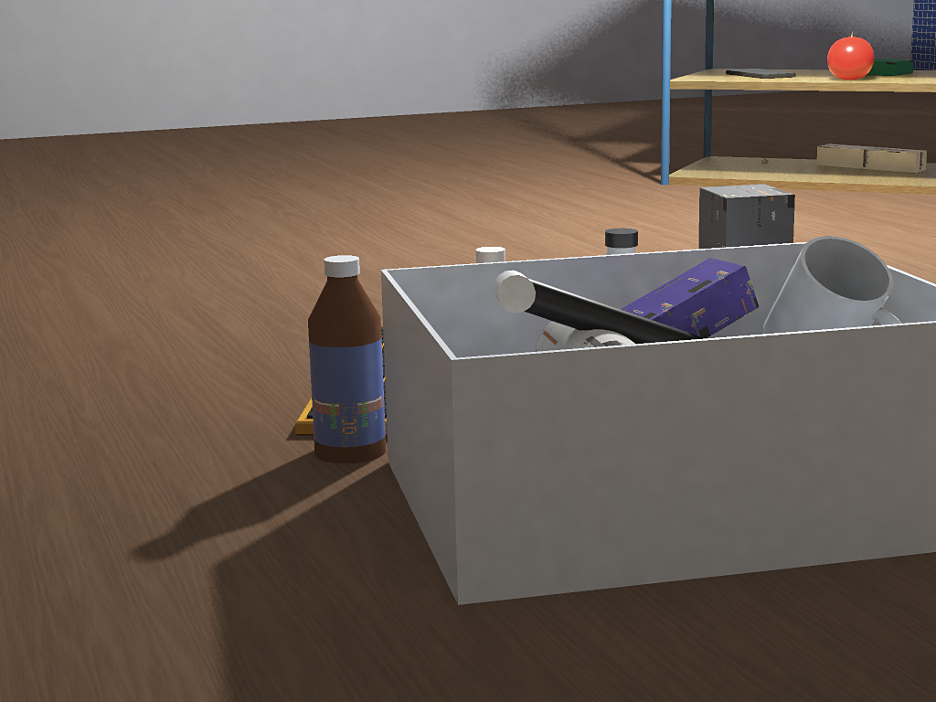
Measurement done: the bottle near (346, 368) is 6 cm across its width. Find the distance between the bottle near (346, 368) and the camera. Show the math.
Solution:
Real size ≈ 6.0 cm (from the question)
Edges: (310, 360), (381, 357)
Size in the image = √((381 − 310)² + (360 − 357)²) = 71 px
Focal length ≈ 1460 px
Depth = focal length × real size ÷ size in the image = 1460 × 6.0 ÷ 71 = 123.4 cm
